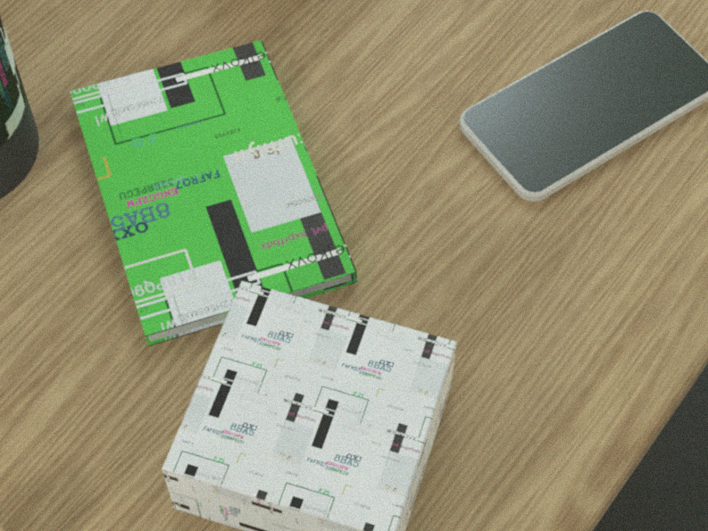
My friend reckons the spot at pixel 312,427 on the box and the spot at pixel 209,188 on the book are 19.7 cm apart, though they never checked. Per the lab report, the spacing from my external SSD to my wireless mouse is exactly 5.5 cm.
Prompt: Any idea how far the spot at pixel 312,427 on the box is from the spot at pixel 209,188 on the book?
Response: 17.9 cm

